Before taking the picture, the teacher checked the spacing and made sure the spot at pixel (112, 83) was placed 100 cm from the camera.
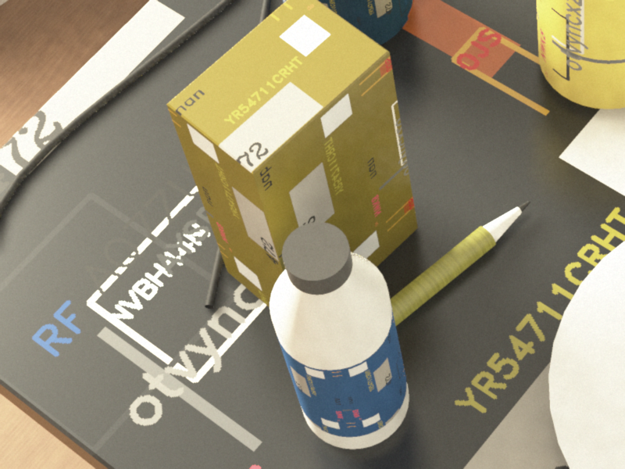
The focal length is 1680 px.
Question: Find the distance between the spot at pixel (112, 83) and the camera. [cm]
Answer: 100

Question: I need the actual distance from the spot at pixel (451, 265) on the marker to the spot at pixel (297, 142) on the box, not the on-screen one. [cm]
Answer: 15.6

